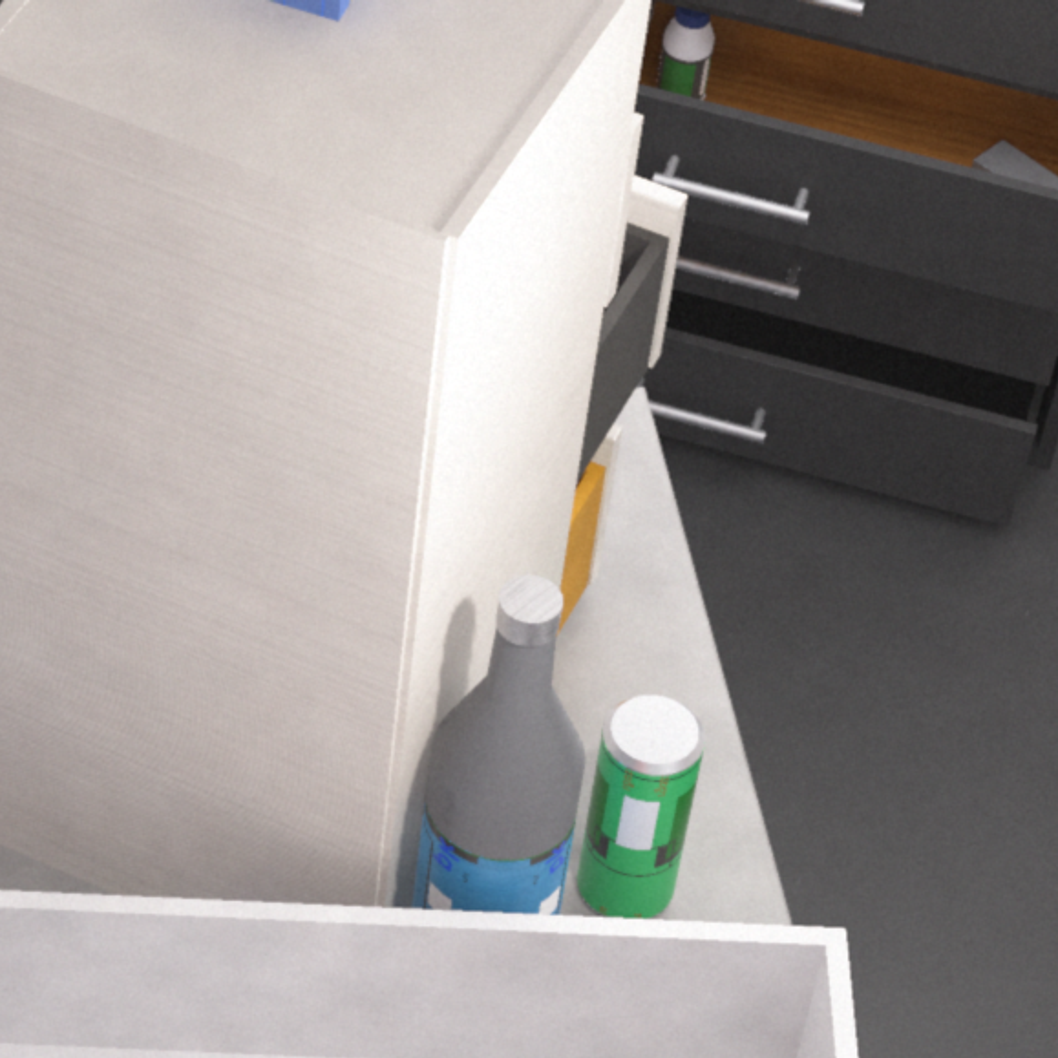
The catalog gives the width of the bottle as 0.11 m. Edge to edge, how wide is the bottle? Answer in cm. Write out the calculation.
Physical span: about 11.0 cm (your figure)
So the width is 11.0 cm.
